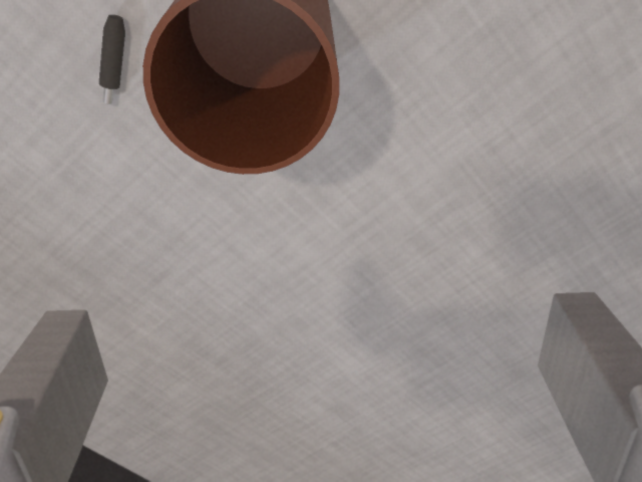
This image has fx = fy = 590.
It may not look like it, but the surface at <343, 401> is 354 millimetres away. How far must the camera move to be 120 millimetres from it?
That comes to 234 millimetres.
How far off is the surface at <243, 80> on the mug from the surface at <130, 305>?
I get 139 millimetres.
